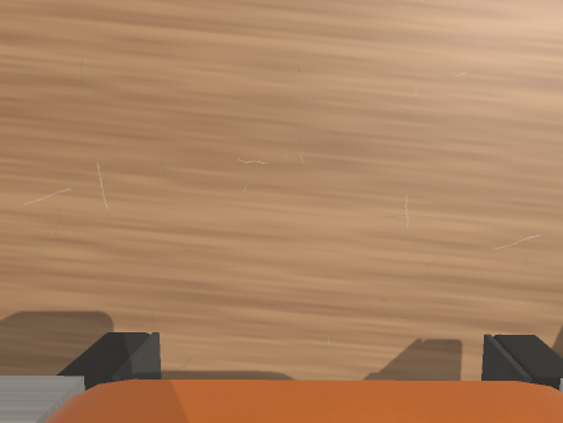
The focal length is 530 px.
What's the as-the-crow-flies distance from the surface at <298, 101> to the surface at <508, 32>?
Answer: approx 6.7 cm
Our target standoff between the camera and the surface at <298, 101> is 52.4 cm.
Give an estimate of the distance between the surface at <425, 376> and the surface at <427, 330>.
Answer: That's roughly 1.6 cm.
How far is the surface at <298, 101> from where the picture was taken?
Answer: The camera is 16.5 cm from the surface at <298, 101>.
